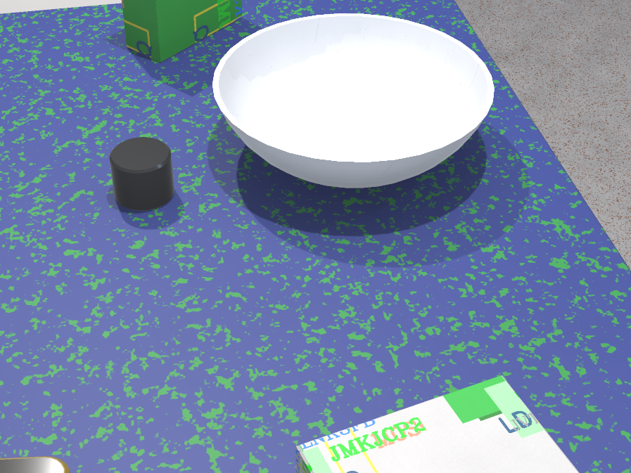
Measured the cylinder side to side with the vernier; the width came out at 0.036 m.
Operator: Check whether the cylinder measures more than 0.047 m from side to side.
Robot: Nope
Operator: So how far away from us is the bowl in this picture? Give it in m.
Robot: Around 0.734 m
